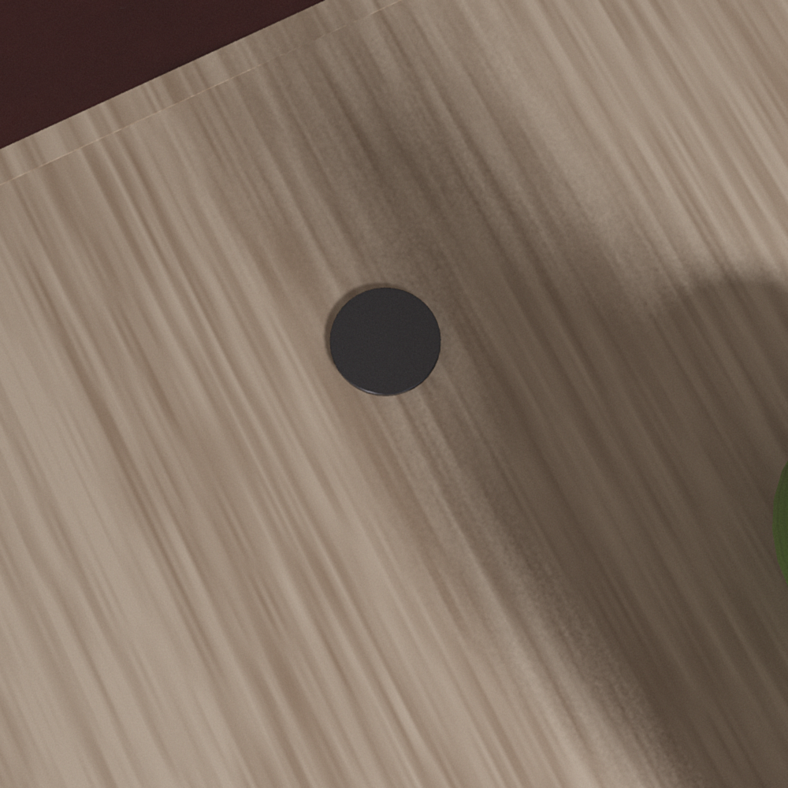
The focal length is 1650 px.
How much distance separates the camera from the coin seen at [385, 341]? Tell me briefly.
Roughly 14.7 in.
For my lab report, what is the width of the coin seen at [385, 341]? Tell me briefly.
Something like 1 in.
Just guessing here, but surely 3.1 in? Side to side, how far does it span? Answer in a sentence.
I'd say 1 in.
